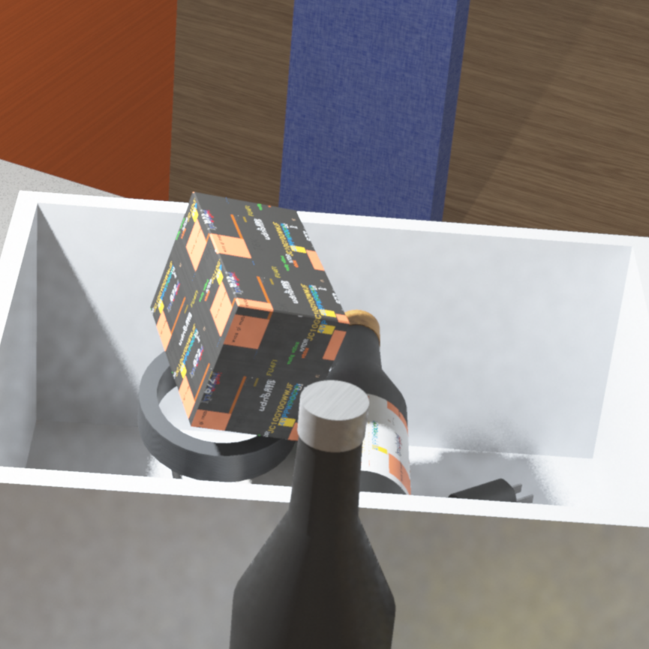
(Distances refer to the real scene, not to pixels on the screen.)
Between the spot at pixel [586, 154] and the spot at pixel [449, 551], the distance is 283.1 cm.
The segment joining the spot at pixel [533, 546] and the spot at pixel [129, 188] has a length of 153.6 cm.
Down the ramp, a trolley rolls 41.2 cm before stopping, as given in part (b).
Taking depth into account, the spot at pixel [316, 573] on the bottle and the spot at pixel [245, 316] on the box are 23.5 cm apart.
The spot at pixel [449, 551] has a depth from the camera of 105 cm.
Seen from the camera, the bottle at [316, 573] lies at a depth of 90.7 cm.
